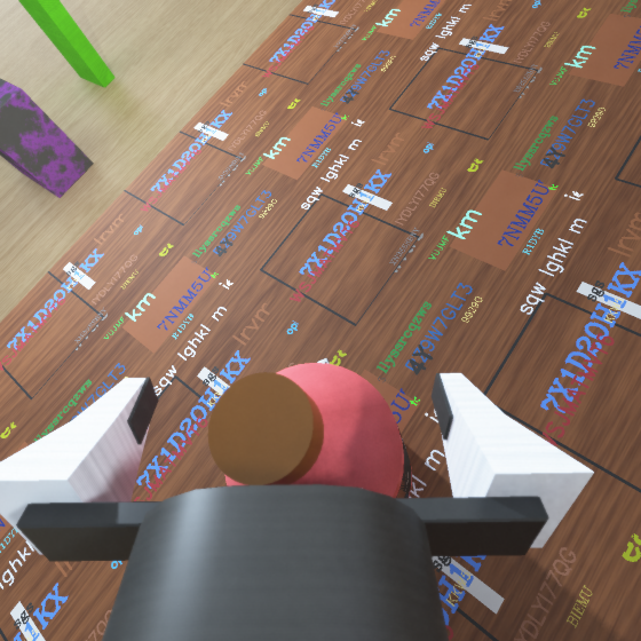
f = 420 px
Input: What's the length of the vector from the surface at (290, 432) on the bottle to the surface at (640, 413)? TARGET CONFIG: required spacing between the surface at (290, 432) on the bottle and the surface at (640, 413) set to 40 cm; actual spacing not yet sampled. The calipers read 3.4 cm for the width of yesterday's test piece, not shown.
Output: 23.9 cm
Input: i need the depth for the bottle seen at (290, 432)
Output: 10.9 cm
